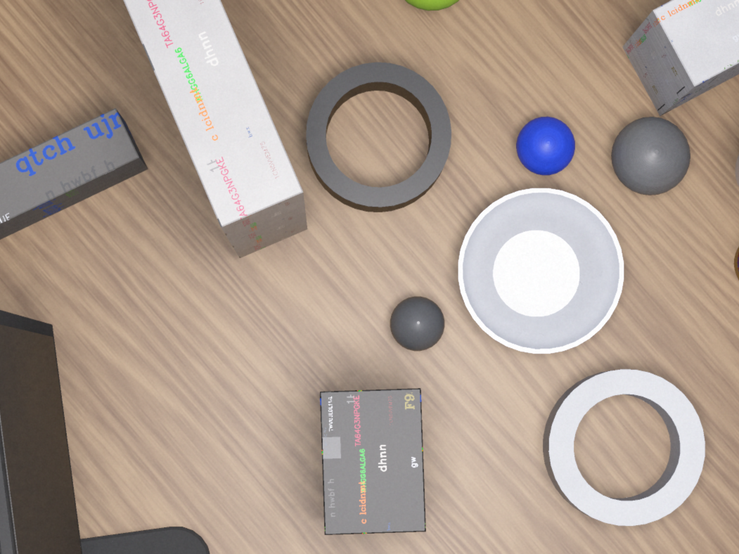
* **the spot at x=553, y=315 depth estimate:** 1.7 metres
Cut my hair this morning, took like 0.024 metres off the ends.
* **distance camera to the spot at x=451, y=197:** 1.7 metres
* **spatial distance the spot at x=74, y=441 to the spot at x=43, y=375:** 0.2 metres
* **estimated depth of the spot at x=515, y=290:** 1.7 metres
